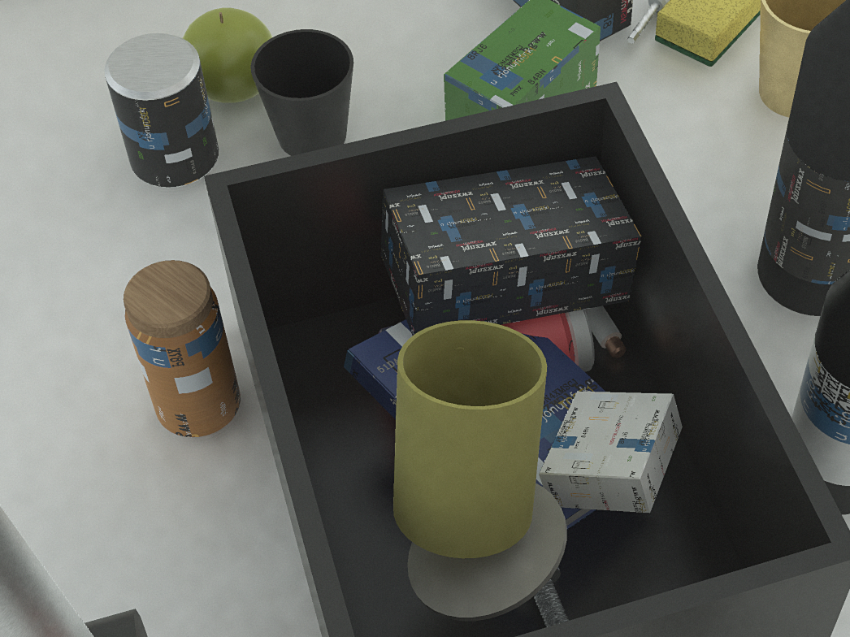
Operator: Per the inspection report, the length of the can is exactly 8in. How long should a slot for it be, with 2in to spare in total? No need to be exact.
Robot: 10in.
